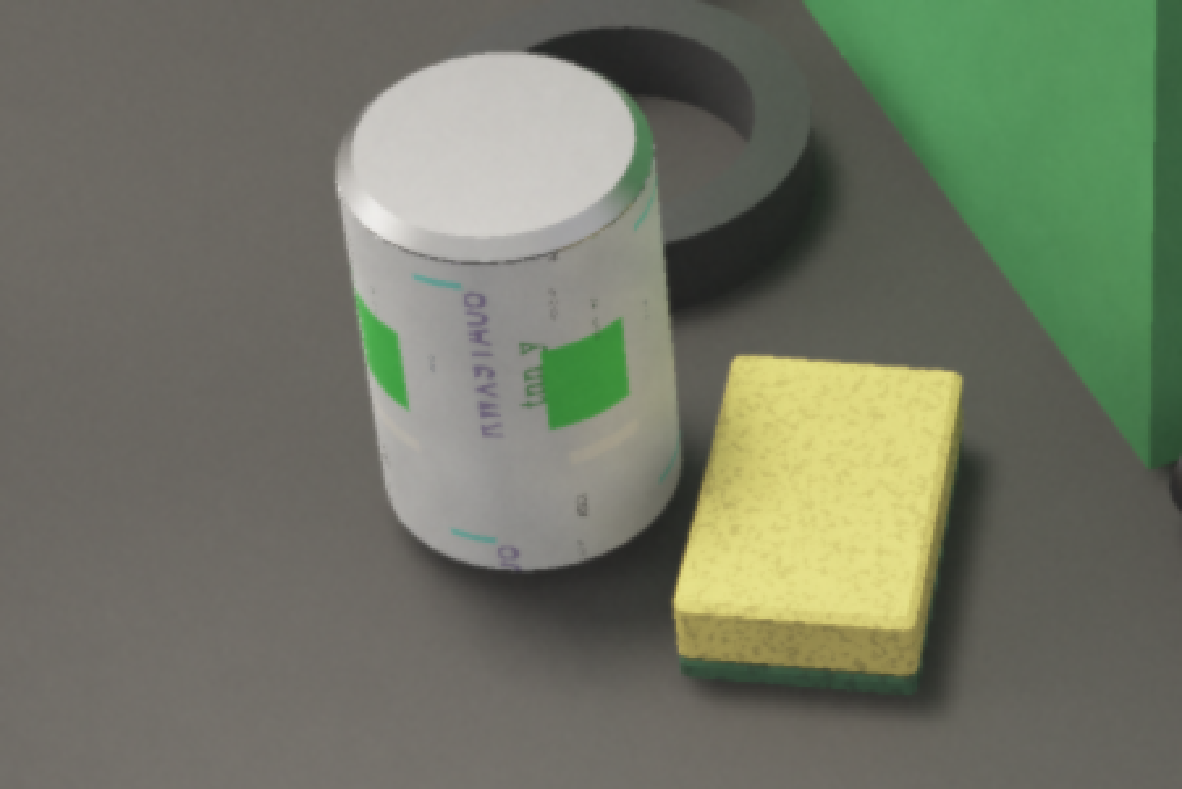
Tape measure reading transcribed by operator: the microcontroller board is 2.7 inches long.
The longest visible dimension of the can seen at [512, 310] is 4.9 inches.
